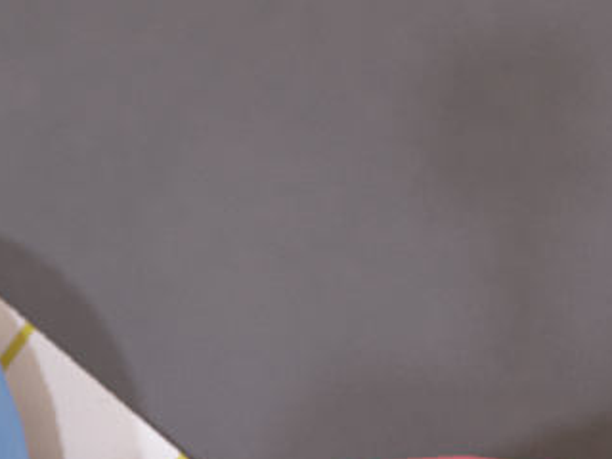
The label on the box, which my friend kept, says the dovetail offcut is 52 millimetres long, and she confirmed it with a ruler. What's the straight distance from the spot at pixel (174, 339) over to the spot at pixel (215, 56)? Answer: Just about 68 millimetres.
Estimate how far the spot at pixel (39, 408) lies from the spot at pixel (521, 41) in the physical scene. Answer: The distance is about 134 millimetres.
